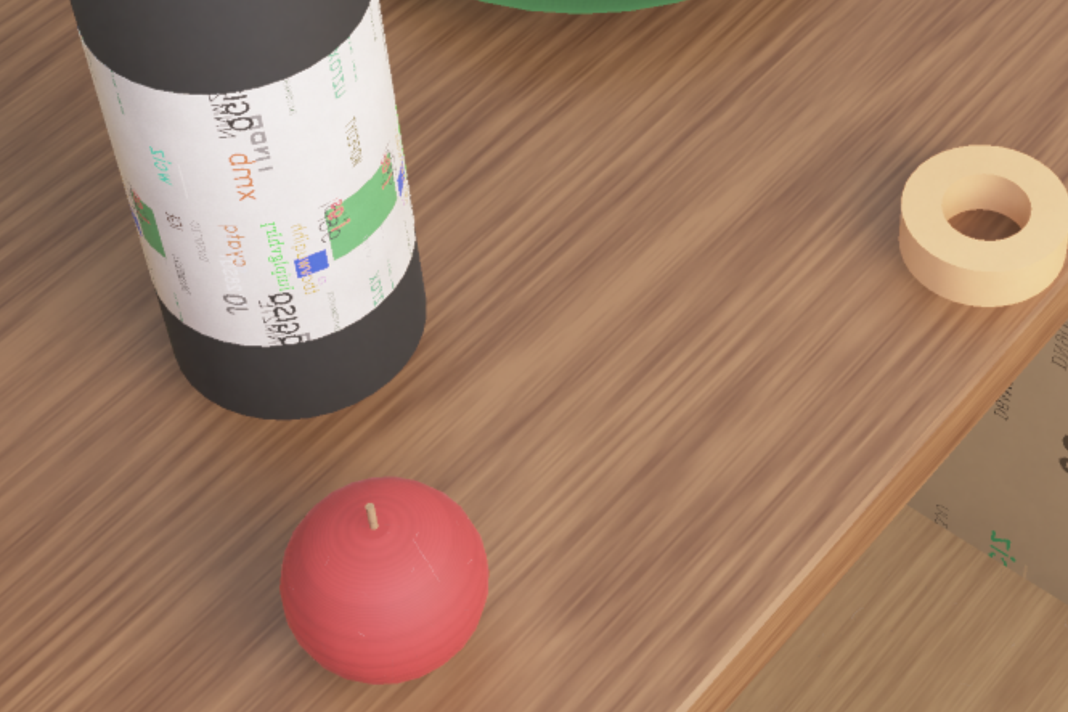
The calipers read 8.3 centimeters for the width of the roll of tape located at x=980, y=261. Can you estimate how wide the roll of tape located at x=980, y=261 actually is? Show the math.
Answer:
Physical span = 8.3 cm (your figure)
There's nothing to calculate: the width is 8.3 cm.
